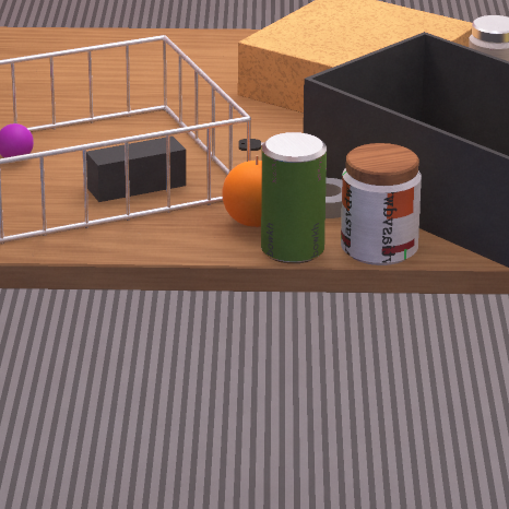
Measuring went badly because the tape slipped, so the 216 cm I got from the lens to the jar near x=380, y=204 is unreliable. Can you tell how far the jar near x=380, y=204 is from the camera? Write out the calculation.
Actual span ≈ 12.5 cm
Endpoints: (379, 265), (382, 143)
Apparent span = √((382 - 379)² + (265 - 143)²) = 122 px
Focal length ≈ 2000 px
Depth = focal length · actual span / apparent span = 2000 · 12.5 / 122 = 204.9 cm
